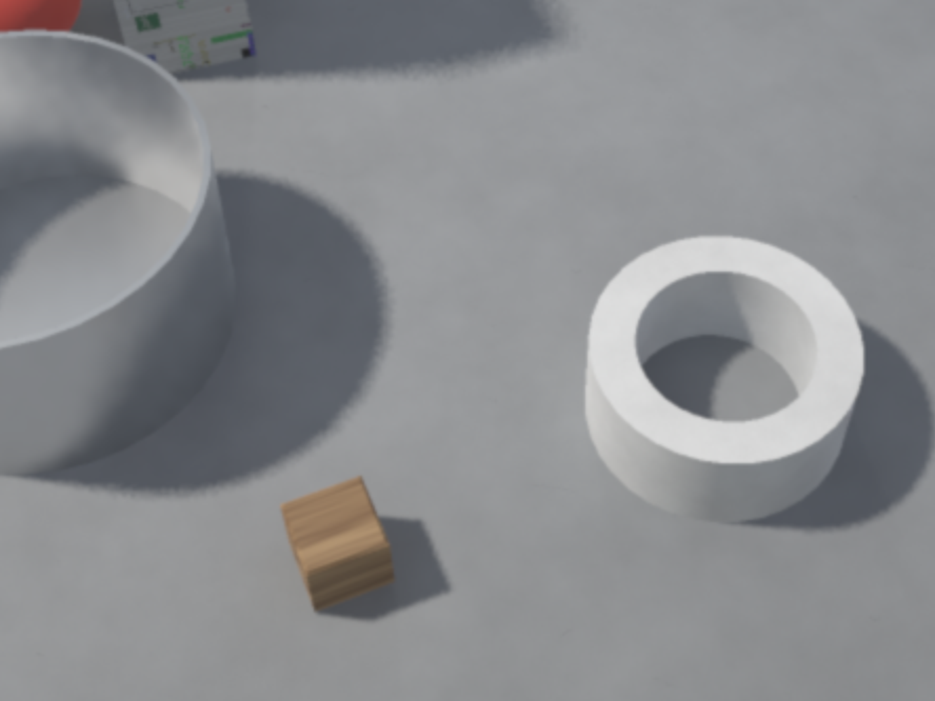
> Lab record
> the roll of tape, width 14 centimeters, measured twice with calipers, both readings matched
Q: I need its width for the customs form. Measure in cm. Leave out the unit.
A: 14
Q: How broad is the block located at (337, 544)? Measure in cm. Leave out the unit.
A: 4.5
